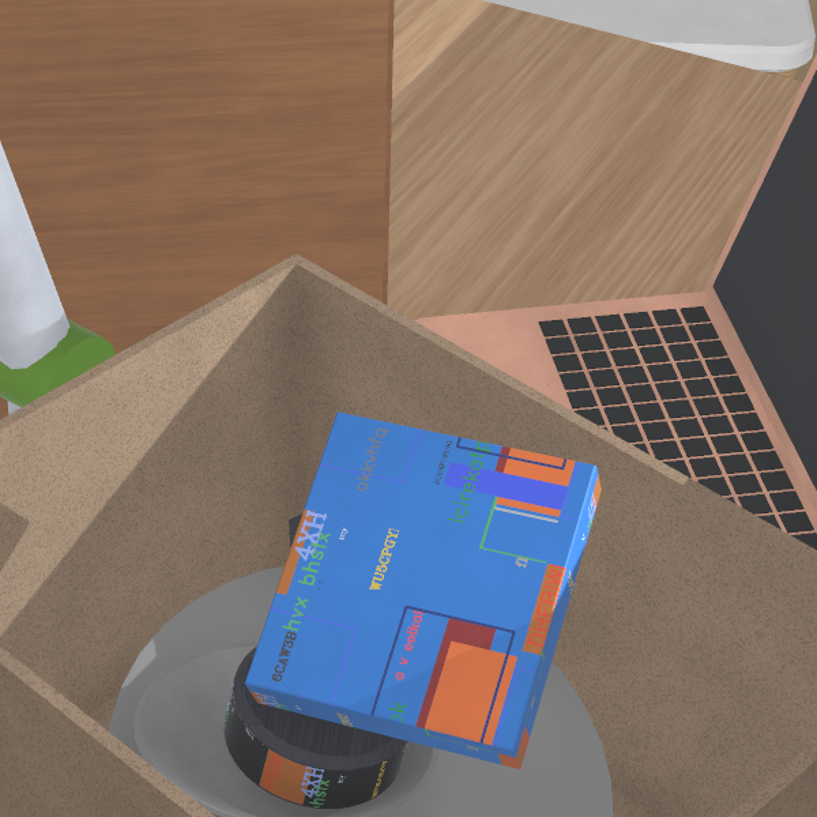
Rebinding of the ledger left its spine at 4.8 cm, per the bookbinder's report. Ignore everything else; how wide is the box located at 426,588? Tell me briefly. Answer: Close to 12.6 cm.
